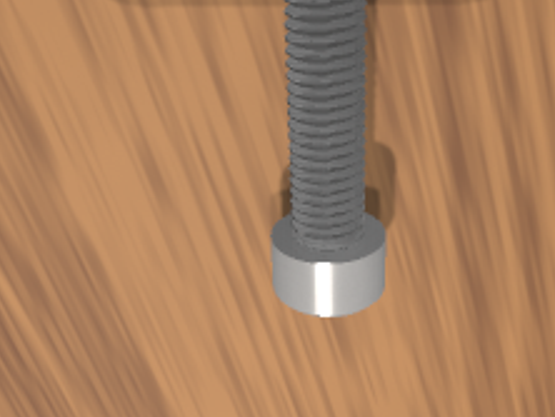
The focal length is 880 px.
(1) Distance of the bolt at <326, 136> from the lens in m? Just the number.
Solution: 0.214
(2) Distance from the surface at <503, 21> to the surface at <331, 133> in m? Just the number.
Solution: 0.055
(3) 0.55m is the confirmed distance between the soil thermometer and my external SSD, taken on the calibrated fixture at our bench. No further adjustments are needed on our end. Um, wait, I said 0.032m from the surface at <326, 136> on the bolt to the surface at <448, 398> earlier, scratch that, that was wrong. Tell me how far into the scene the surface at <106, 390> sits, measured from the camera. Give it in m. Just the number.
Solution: 0.282
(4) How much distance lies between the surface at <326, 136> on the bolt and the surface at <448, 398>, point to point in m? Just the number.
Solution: 0.115
